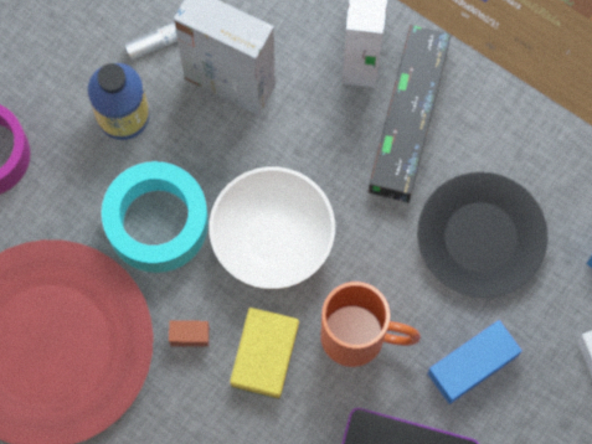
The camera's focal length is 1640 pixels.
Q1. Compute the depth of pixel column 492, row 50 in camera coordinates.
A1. Around 8.3 feet.

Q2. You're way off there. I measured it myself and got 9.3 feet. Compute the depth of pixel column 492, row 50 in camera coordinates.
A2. 9.3 feet, as you mentioned.

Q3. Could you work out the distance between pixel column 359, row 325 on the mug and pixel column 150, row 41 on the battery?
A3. 1.5 feet

